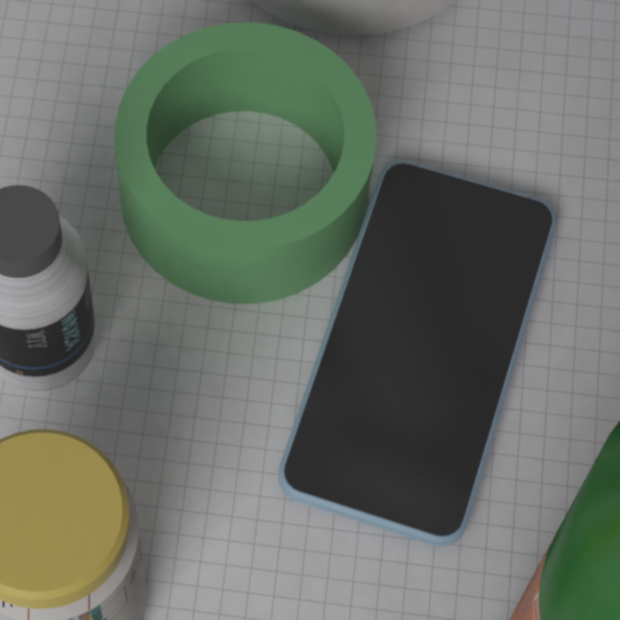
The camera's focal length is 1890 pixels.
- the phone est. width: 7.2 cm
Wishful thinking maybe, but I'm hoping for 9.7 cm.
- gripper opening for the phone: 7.2 cm
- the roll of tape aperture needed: 9.8 cm
